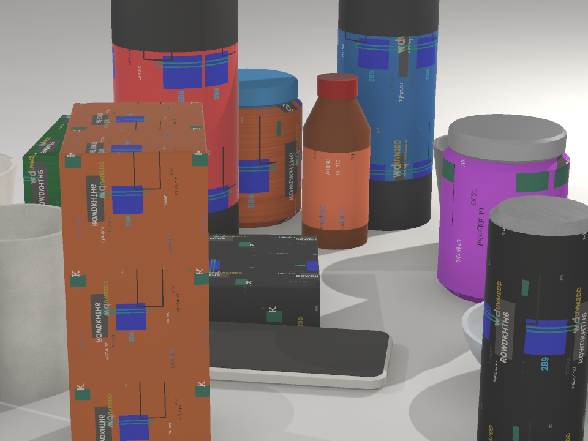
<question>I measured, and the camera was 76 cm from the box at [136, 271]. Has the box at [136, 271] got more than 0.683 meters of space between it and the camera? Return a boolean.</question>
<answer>True</answer>
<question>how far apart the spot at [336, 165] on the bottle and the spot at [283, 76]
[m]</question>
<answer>0.137 meters</answer>
